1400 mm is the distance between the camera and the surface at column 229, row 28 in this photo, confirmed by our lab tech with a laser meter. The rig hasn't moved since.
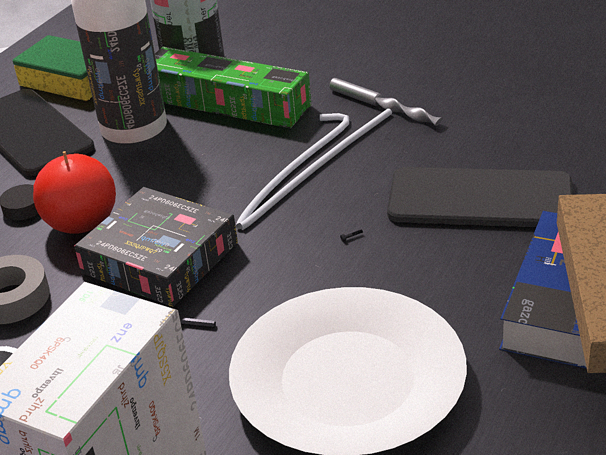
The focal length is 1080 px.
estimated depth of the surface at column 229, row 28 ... 1400 mm
